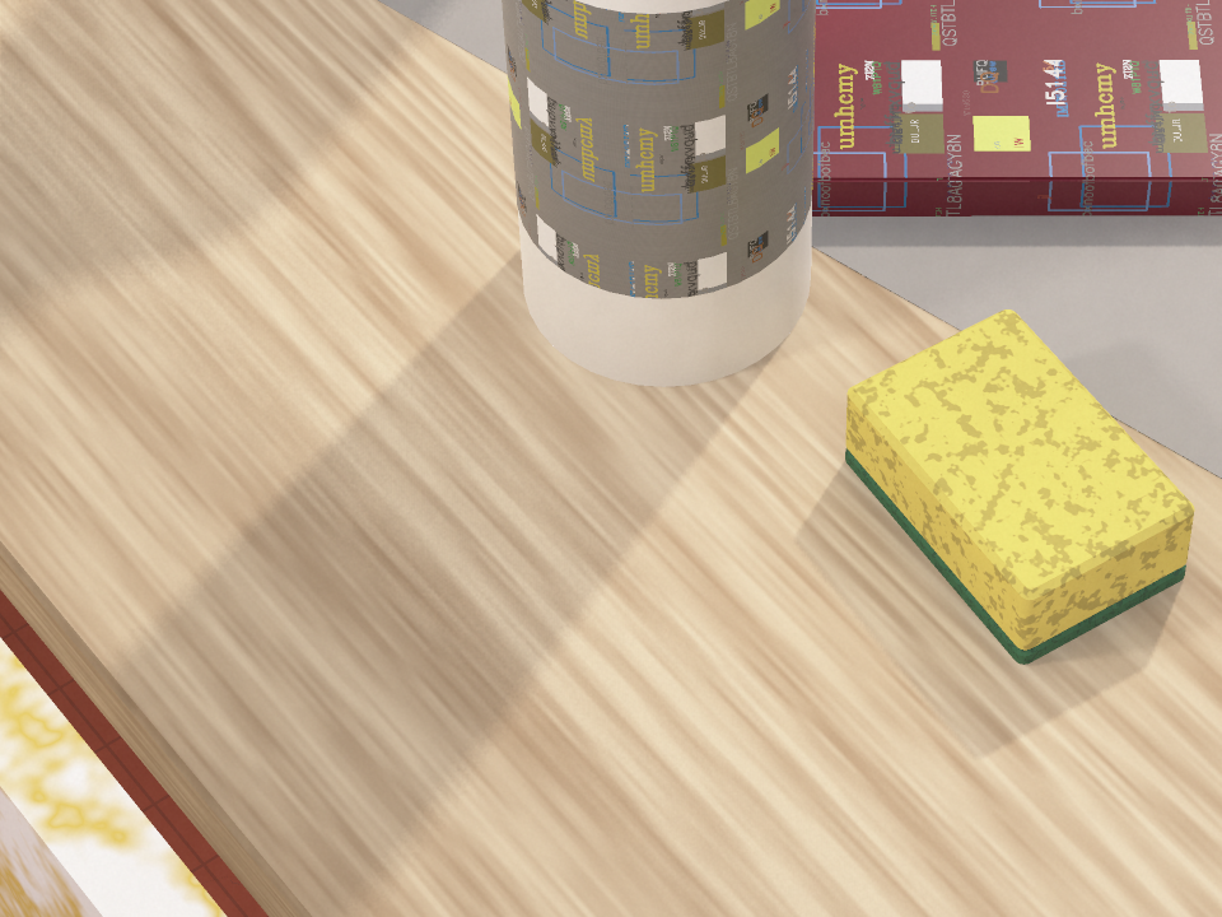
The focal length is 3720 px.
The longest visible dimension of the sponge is 95 mm.
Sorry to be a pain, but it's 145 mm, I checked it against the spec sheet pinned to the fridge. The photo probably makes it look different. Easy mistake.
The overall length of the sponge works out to 145 mm.
